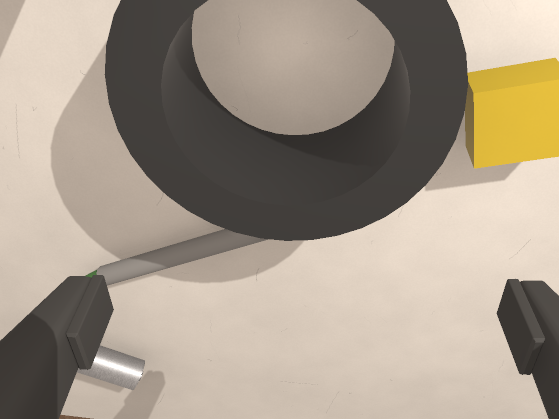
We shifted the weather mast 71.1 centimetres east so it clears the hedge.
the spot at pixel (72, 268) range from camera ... 28.7 centimetres
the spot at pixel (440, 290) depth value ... 27.9 centimetres
